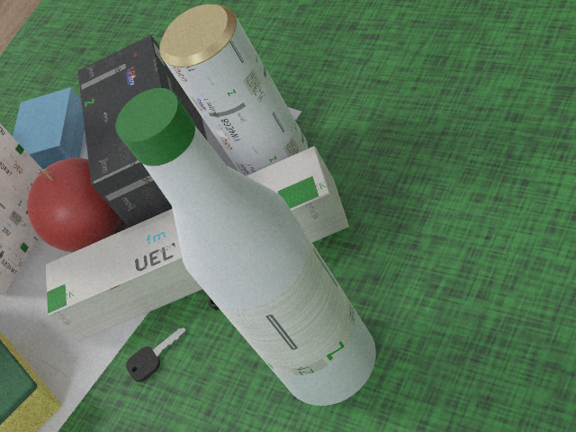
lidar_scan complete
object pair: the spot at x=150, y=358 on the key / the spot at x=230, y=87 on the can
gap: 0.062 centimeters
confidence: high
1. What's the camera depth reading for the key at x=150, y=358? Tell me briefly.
About 63 centimeters from the camera.
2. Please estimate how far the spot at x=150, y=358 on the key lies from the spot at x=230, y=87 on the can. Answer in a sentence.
It looks closer to 18 centimeters, so I'd double-check that 0.062 centimeters.
